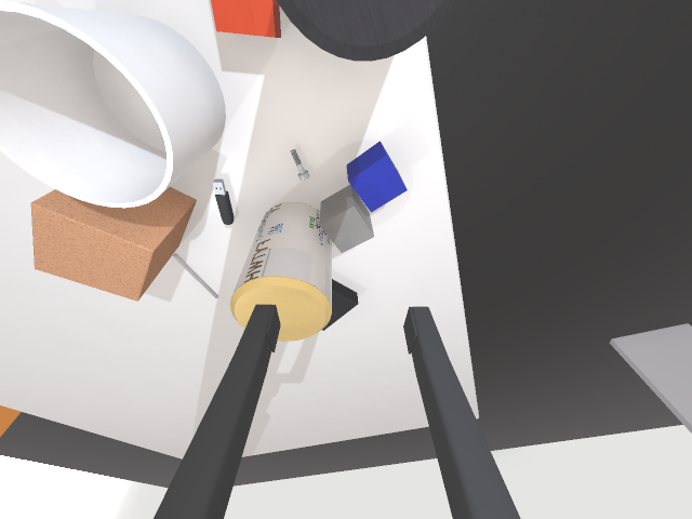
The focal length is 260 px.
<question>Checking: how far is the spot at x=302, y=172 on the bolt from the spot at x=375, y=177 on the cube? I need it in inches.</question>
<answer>It comes to 2.6 inches.</answer>
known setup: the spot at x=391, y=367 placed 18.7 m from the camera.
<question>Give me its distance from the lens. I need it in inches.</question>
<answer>About 18.7 inches, going by the photo. Is 18.7 m a typo?</answer>
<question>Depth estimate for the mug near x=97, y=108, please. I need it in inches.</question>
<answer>7.2 inches.</answer>
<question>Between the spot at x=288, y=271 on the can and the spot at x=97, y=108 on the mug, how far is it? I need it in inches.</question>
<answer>Estimated: 7 inches.</answer>
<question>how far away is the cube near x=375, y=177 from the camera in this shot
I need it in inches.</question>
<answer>8 inches or so.</answer>
